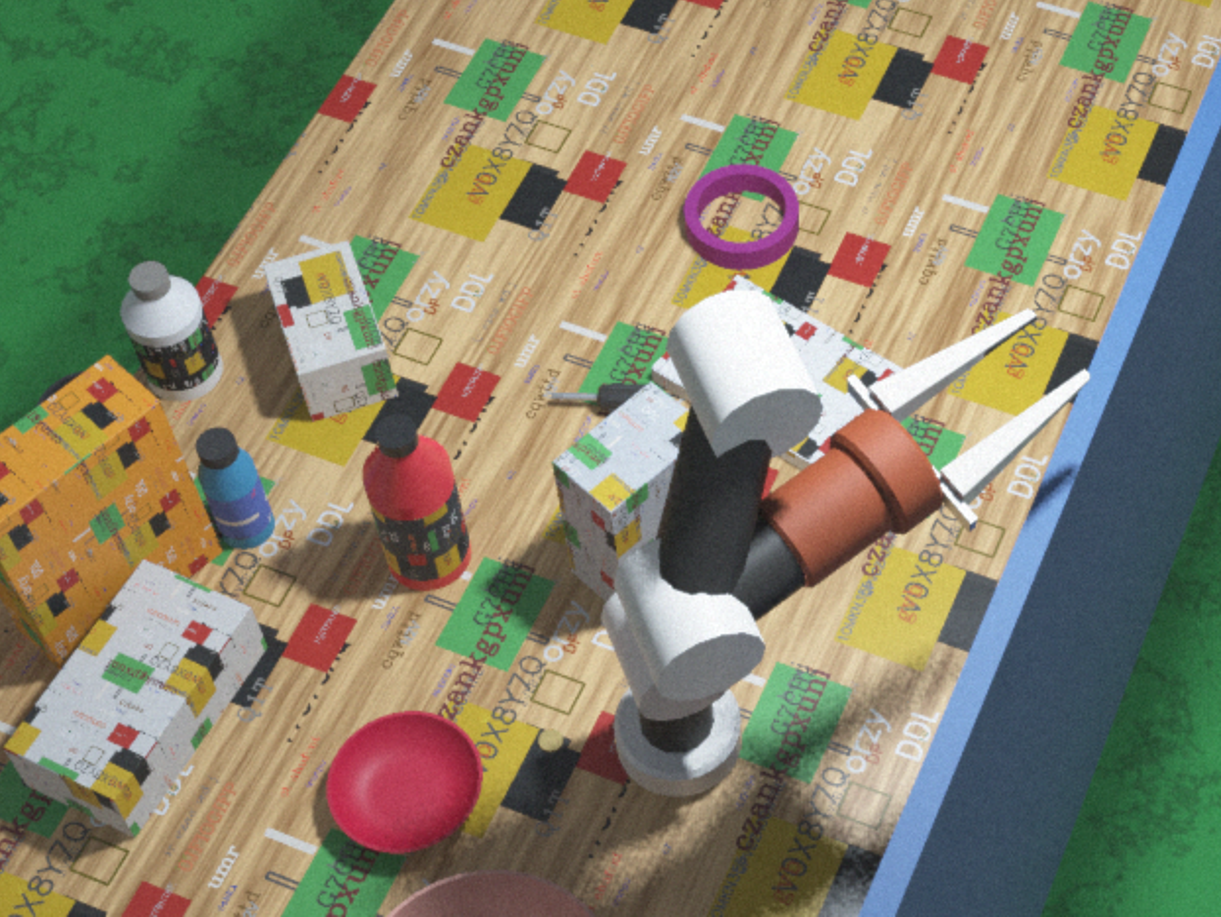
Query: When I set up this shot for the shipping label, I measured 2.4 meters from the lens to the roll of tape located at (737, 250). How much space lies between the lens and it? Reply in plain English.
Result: The z-distance from the camera to the roll of tape located at (737, 250) is 2.4 meters.
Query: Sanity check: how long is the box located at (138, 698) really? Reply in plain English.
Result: The longest visible dimension of the box located at (138, 698) is 0.22 meters.
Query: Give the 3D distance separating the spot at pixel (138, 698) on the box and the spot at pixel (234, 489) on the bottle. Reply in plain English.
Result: The segment joining the spot at pixel (138, 698) on the box and the spot at pixel (234, 489) on the bottle has a length of 0.21 meters.
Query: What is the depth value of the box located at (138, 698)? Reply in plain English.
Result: Along the camera's viewing axis, the box located at (138, 698) is 2.07 meters out.
